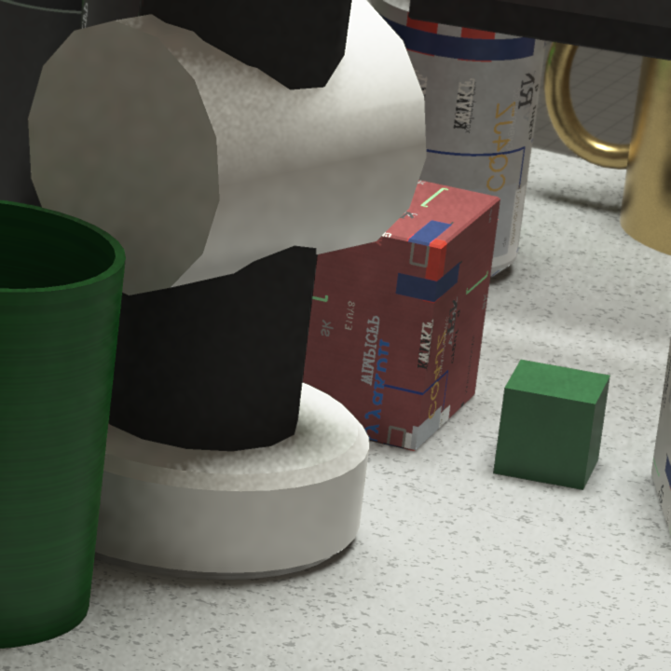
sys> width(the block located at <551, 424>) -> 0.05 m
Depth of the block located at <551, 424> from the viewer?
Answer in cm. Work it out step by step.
Actual size ≈ 5.0 cm, as given
Edges: (500, 415), (601, 433)
Apparent size = √((601 − 500)² + (433 − 415)²) = 103 px
Focal length ≈ 5040 px
Distance from the camera = focal length × actual size ÷ apparent size = 5040 × 5.0 ÷ 103 = 244.7 cm
